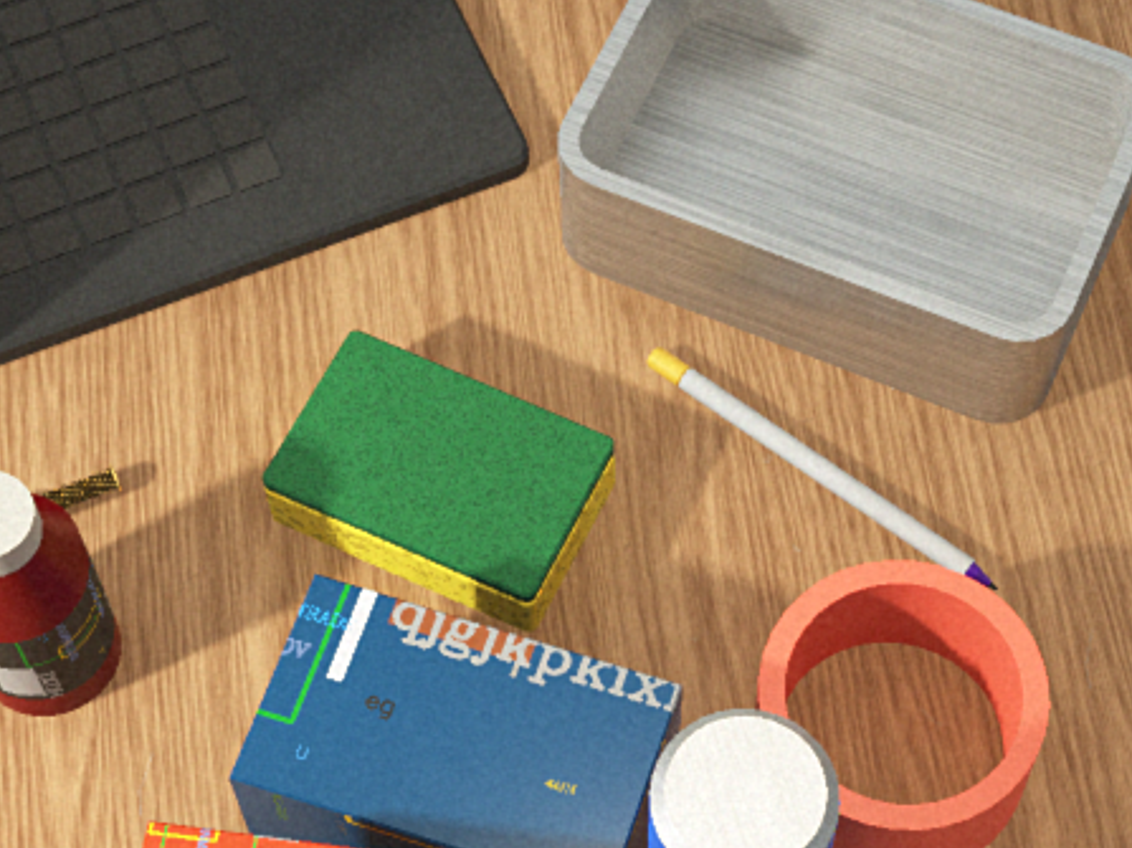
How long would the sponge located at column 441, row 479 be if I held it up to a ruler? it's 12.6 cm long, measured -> 12.6 cm
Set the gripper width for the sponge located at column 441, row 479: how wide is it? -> 8.5 cm
